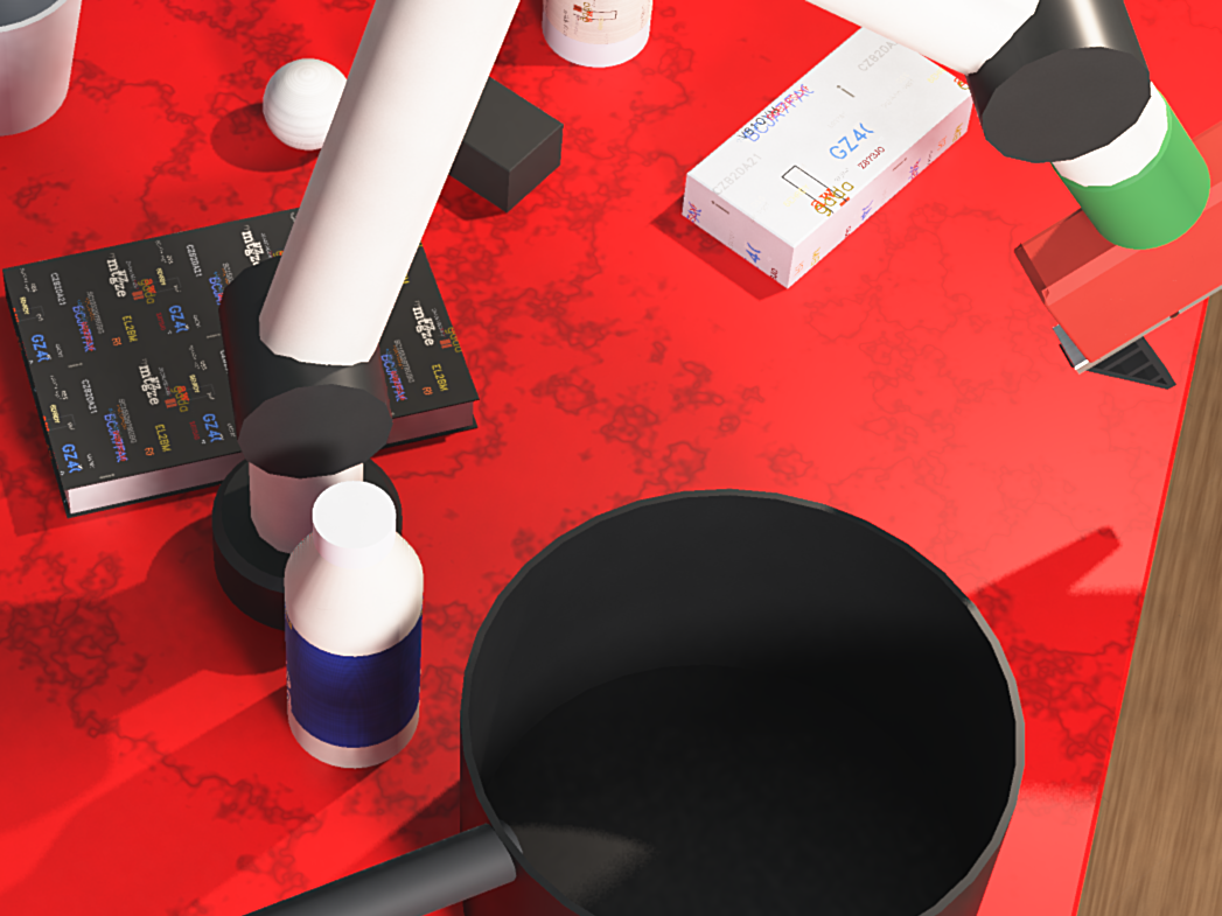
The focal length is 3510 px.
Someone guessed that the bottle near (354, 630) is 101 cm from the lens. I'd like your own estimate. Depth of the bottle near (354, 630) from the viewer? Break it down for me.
Actual span ≈ 5.1 cm
Endpoints: (285, 624), (421, 624)
Span in the image = 421 − 285 = 136 px
Distance = focal length × actual span ÷ span in the image = 3510 × 5.1 ÷ 136 = 131.6 cm
